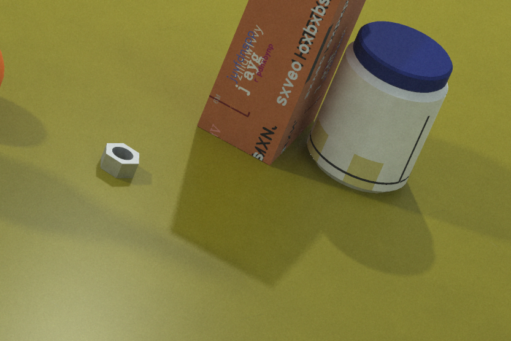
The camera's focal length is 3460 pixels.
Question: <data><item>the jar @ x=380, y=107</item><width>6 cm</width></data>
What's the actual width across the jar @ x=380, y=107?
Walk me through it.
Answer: Actual size ≈ 6.0 cm (your figure)
There's nothing to calculate: the width is 6.0 cm.
